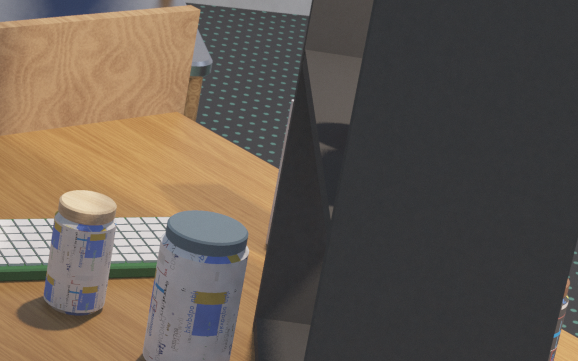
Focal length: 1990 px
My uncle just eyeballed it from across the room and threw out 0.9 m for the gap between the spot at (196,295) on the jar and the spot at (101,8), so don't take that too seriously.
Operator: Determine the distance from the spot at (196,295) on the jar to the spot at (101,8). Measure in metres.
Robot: roughly 1.71 m
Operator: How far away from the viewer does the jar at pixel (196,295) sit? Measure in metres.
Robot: roughly 1.91 m
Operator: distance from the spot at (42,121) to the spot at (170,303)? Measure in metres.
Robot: roughly 0.65 m
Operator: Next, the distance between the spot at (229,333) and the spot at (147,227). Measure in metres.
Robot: roughly 0.32 m
